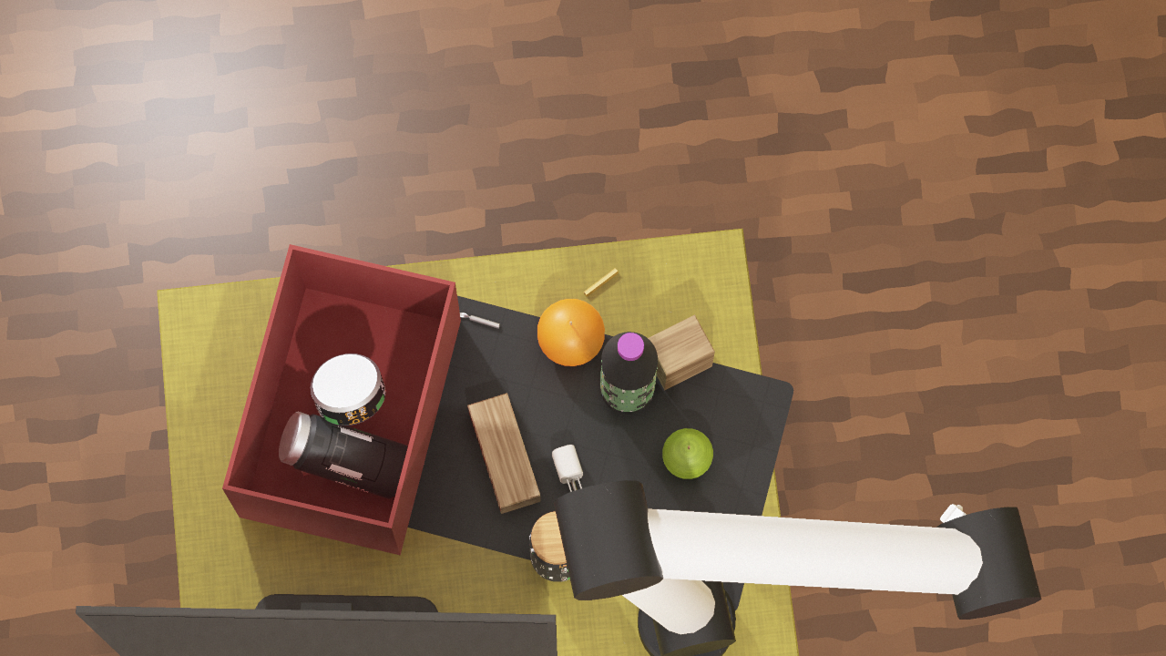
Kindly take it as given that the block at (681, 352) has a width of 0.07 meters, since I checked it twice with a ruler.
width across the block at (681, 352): 0.07 meters
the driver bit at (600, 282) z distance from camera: 3.67 meters
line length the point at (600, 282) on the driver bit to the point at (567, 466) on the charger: 0.26 meters
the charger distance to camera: 3.58 meters
